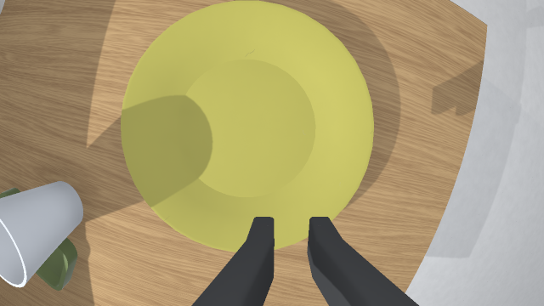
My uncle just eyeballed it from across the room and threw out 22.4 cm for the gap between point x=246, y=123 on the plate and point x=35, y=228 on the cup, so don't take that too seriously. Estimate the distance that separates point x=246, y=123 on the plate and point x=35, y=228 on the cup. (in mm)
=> About 202 mm.
